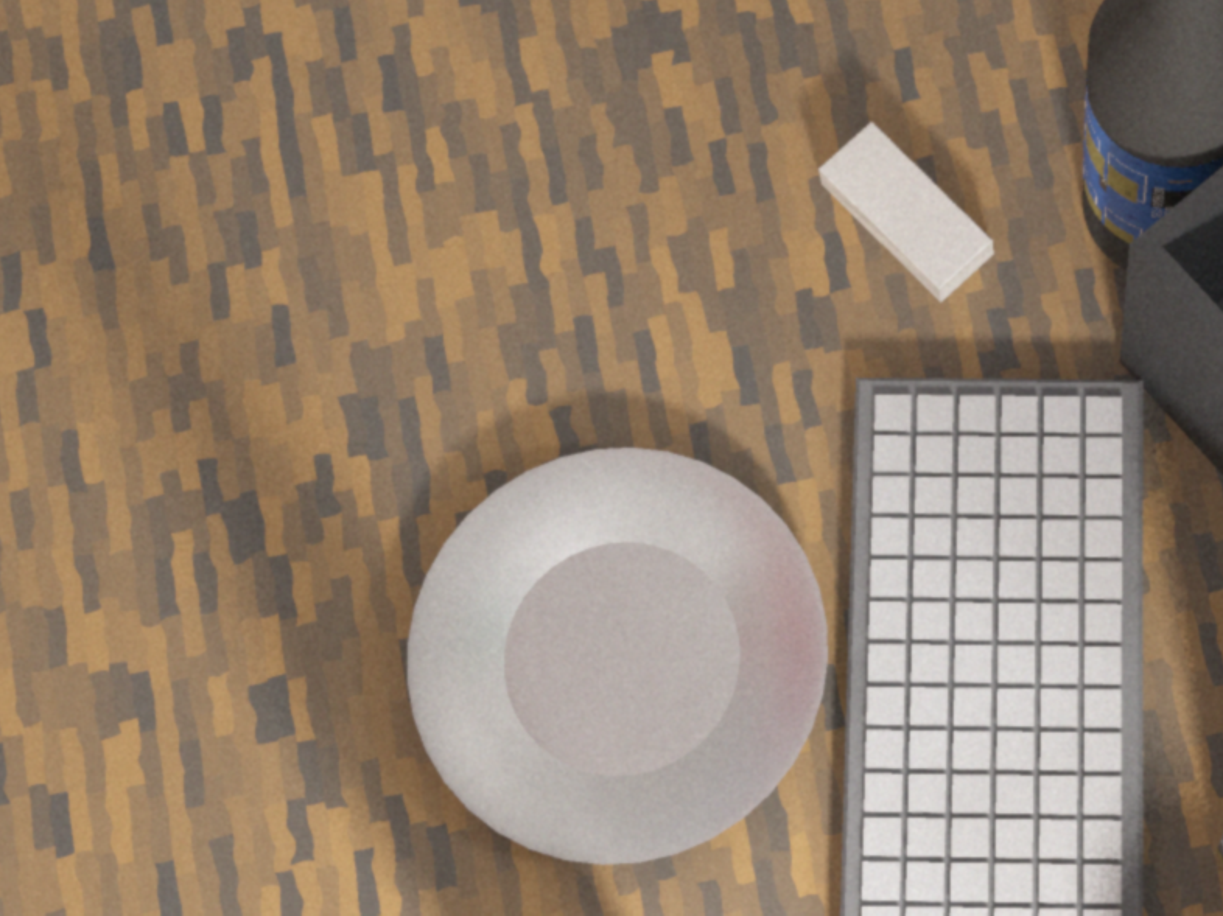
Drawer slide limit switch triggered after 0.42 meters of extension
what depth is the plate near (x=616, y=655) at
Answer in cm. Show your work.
True span ≈ 18.5 cm
Opposite edges: (408, 656), (827, 656)
Apparent span = 827 - 408 = 419 px
Focal length ≈ 2930 px
Distance from the camera = focal length × true span / apparent span = 2930 × 18.5 / 419 = 129.4 cm
